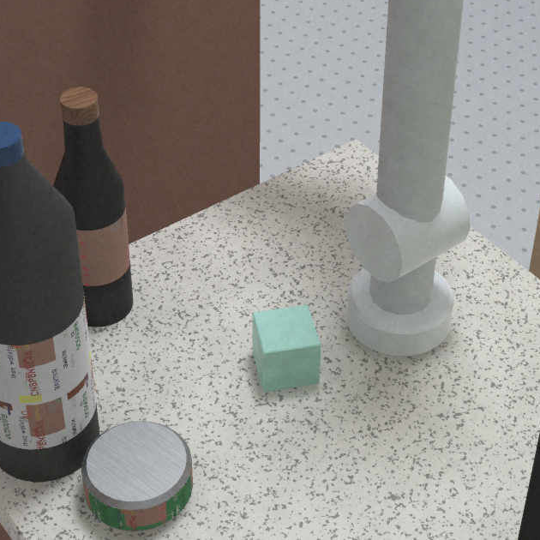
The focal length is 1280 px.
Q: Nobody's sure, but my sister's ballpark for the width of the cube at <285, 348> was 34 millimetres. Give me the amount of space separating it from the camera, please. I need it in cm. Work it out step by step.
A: Actual span ≈ 5.9 cm
Endpoints: (252, 353), (318, 342)
Span in pixels = √((318 − 252)² + (353 − 342)²) = 67 px
Distance = focal length × actual span / span in pixels = 1280 × 5.9 / 67 = 112.7 cm
